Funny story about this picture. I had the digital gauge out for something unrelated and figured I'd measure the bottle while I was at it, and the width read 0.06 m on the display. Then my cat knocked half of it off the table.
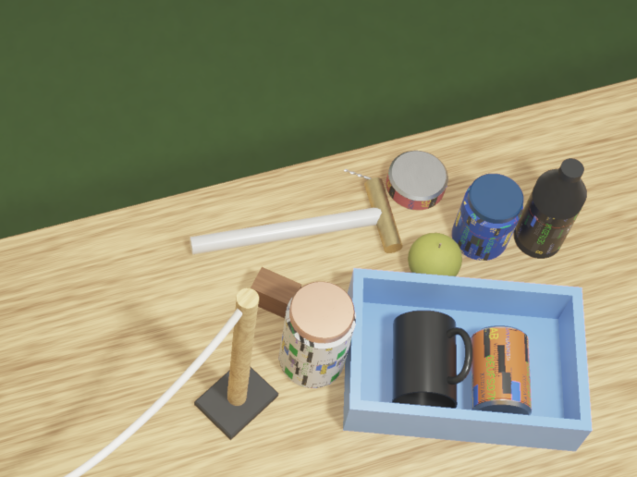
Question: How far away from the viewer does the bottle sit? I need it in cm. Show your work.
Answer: Real size = 6.0 cm (as stated)
Endpoints: (530, 196), (575, 219)
Size in pixels = sqrt((575 - 530)**2 + (219 - 196)**2) = 51 px
Focal length ~ 1290 px
Distance from the camera = focal length * real size / size in pixels = 1290 * 6.0 / 51 = 151.8 cm
